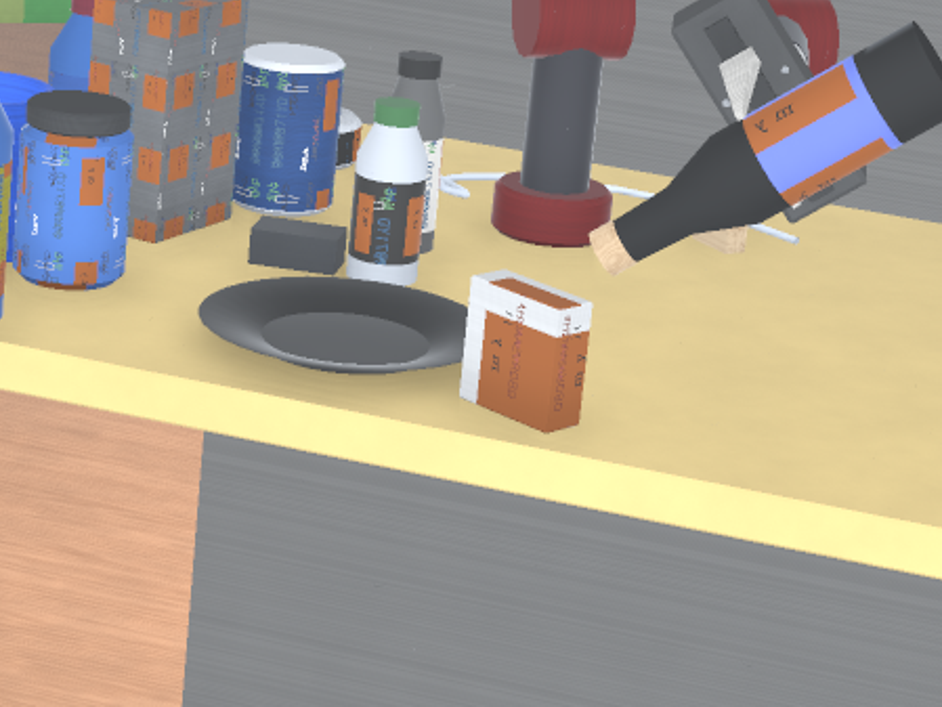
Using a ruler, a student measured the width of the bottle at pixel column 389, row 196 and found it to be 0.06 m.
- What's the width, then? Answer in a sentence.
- The true width of the bottle at pixel column 389, row 196 is 0.06 m.
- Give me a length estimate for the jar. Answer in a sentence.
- The span of the jar along its longest direction is 0.17 m.
